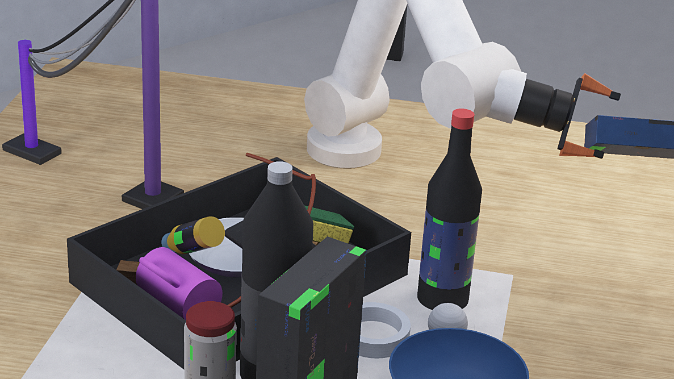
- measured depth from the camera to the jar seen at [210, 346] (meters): 1.58
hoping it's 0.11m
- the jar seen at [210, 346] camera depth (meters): 1.58
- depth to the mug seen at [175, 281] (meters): 1.79
